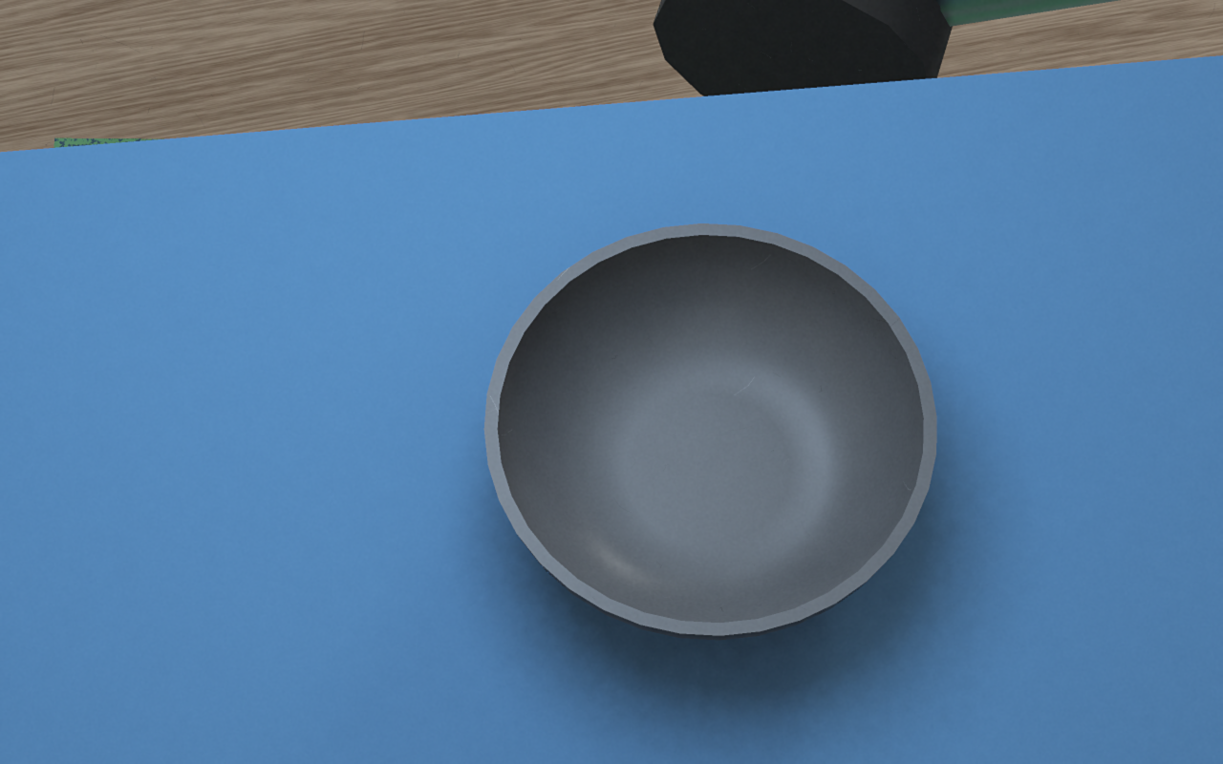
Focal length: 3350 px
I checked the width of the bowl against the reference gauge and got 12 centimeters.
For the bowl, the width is 12 centimeters.
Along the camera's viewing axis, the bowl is 92.2 centimeters out.
